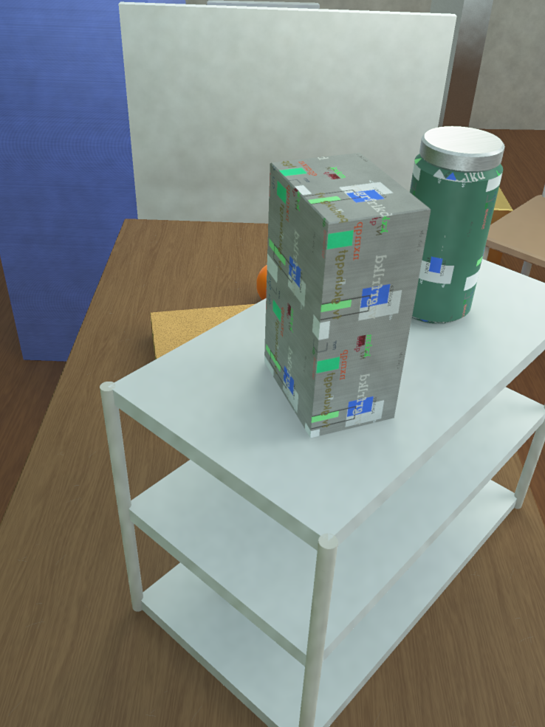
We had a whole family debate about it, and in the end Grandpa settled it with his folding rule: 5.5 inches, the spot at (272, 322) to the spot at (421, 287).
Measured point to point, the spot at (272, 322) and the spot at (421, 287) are 5.5 inches apart.
